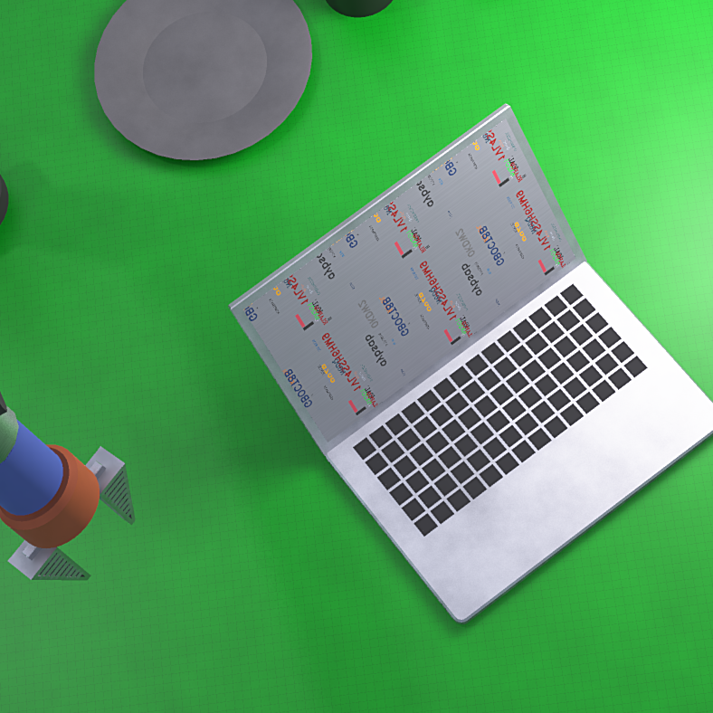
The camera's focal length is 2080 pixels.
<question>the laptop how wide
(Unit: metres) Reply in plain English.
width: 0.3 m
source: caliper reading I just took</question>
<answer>The laptop has a width of 0.3 m.</answer>
